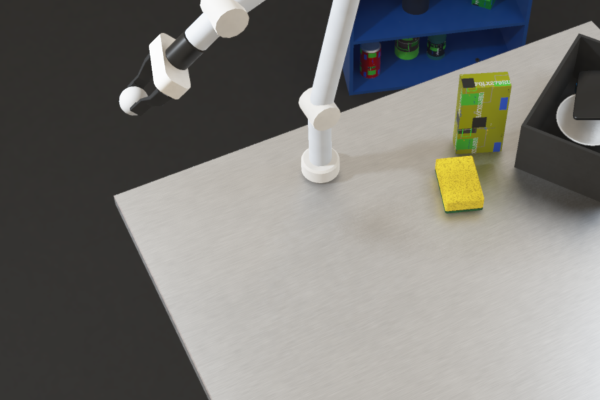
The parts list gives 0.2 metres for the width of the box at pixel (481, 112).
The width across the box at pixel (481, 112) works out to 0.2 metres.
